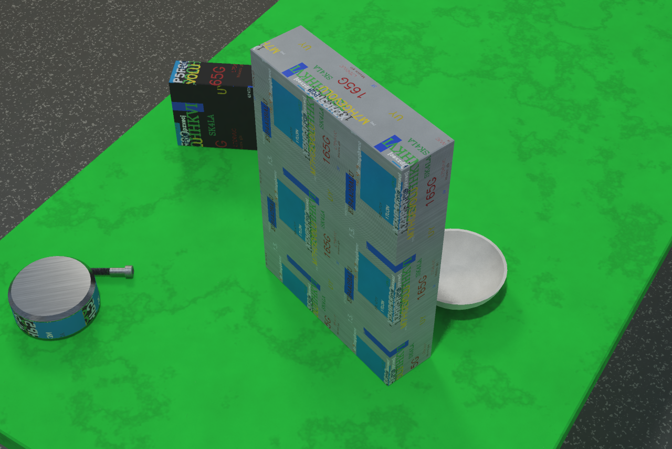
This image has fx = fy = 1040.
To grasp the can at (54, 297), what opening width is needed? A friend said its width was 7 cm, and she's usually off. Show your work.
Distance ≈ 101.5 cm
Edges: (12, 311), (96, 283)
Span in pixels = √((96 − 12)² + (311 − 283)²) = 89 px
Physical span = distance × span in pixels ÷ focal length = 101.5 × 89 ÷ 1040 = 8.7 cm
